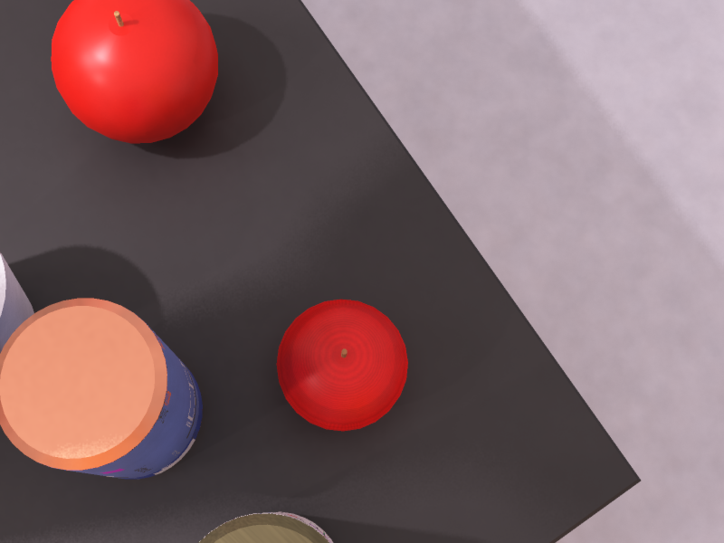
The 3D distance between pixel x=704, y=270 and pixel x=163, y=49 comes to 37.8in.
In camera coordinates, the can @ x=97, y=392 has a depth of 14in.
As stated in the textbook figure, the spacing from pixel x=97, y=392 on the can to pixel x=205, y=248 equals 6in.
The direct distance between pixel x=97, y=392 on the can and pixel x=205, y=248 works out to 6in.
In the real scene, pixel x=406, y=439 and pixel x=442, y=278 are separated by 3.4in, point to point.
